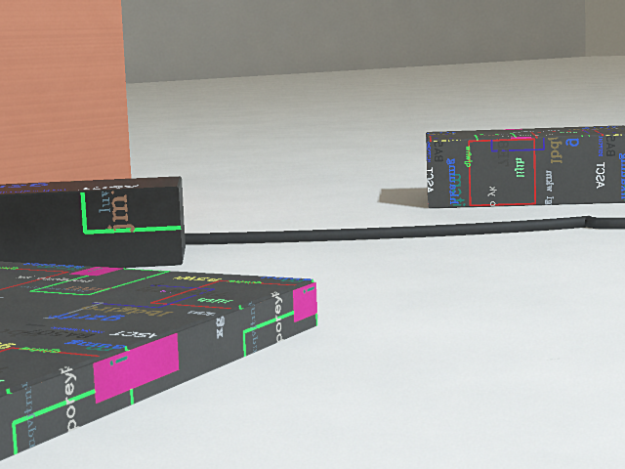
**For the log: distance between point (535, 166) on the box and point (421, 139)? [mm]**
Approximately 546 mm

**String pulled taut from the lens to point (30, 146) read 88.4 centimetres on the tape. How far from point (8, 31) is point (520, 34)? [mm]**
Approximately 5150 mm

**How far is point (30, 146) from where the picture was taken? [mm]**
884 mm

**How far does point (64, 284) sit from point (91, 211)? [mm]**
Approximately 141 mm

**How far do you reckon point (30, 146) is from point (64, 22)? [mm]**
Approximately 88 mm

